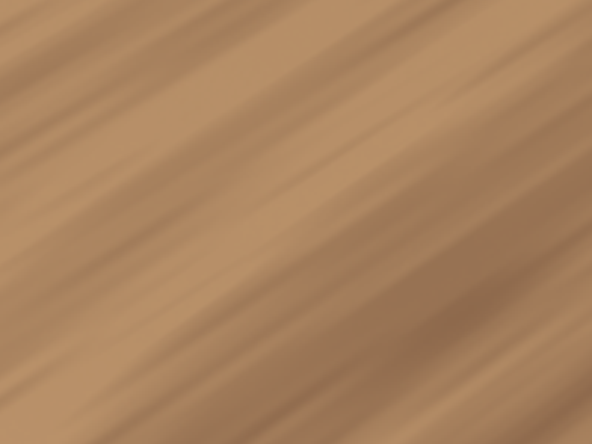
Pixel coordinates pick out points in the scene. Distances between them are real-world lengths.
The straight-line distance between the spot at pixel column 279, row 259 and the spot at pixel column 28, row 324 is 2.8 centimeters.
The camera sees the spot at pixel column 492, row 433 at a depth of 16.2 centimeters.
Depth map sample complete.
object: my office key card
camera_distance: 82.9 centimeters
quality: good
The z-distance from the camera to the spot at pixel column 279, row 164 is 17.3 centimeters.
